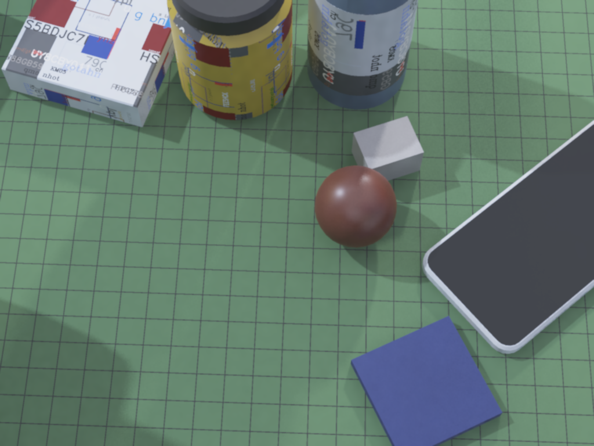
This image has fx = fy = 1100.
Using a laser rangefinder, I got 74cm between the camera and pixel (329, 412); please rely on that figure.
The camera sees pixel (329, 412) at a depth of 74cm.
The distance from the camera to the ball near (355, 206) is 74cm.
